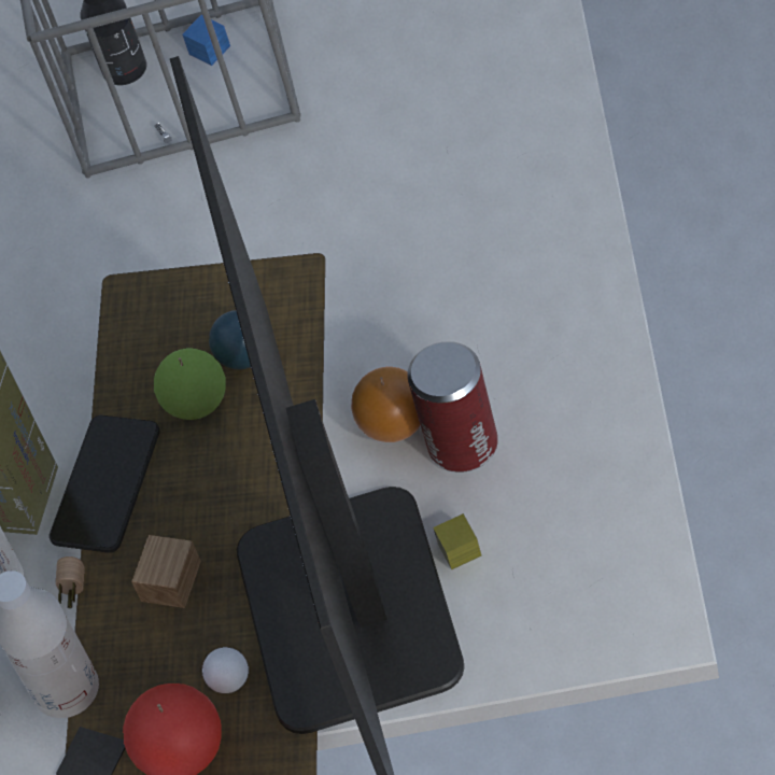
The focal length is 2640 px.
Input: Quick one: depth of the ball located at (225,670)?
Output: About 2.3 metres from the camera.
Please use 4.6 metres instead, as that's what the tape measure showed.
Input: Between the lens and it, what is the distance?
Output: That's 4.6 metres.
